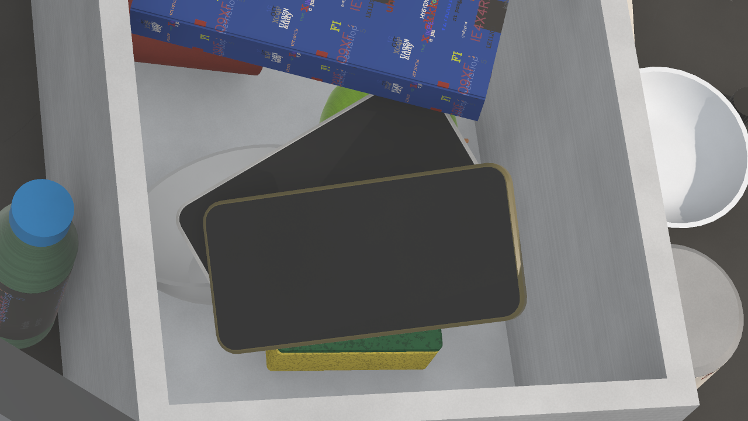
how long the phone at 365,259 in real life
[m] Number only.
0.16
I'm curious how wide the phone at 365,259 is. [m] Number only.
0.08
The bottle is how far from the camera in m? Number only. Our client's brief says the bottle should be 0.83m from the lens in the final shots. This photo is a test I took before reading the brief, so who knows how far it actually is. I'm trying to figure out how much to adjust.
1.22
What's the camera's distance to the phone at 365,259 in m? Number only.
1.22
